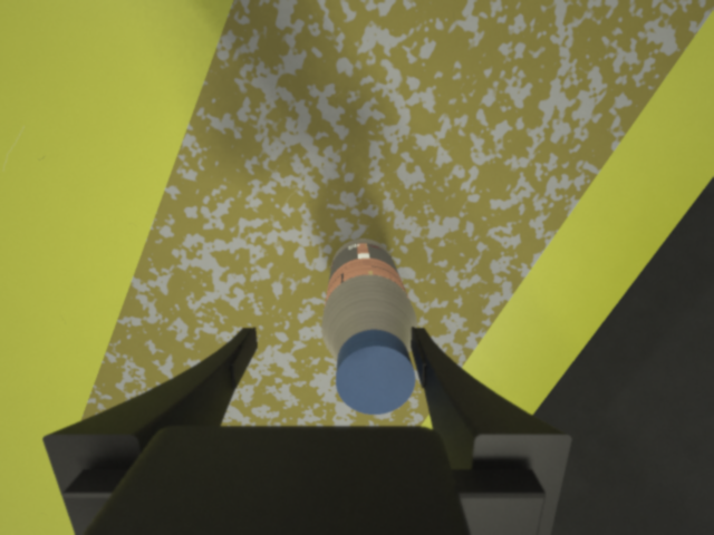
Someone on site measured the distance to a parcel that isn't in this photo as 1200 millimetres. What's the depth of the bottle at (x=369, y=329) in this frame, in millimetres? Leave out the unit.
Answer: 143
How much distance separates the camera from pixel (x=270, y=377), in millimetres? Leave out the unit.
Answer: 292
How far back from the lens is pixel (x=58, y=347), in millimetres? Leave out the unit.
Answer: 280
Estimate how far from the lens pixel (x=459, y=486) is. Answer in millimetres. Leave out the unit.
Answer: 63
